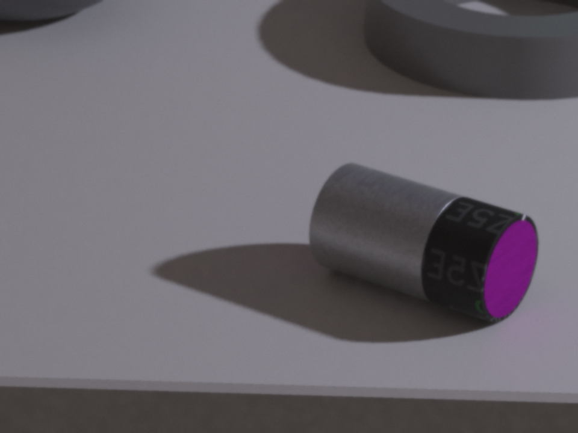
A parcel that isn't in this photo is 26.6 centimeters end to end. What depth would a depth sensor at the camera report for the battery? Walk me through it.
True span ≈ 6.8 cm
Opposite edges: (314, 204), (532, 276)
Span in the image = √((532 − 314)² + (276 − 204)²) = 230 px
Focal length ≈ 2510 px
Distance = focal length × true span ÷ span in the image = 2510 × 6.8 ÷ 230 = 74.2 cm
